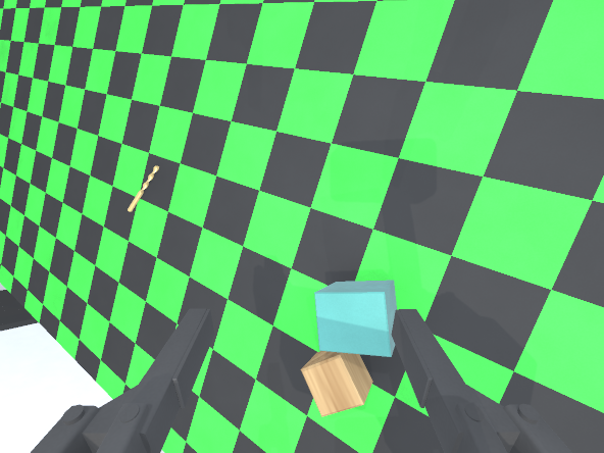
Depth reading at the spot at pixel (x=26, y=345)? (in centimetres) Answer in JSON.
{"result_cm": 116}
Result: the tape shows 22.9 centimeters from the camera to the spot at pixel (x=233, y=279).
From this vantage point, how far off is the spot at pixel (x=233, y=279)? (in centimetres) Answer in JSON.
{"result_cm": 22.9}
